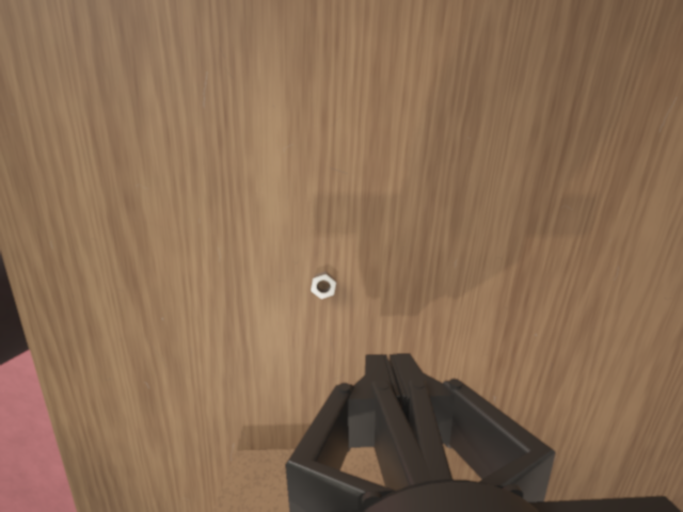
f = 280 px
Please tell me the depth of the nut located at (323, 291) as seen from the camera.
16.4 cm
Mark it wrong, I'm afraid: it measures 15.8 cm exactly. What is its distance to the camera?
15.8 cm
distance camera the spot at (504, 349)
17.2 cm
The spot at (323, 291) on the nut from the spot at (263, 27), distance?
13.1 cm
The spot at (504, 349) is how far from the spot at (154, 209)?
21.9 cm
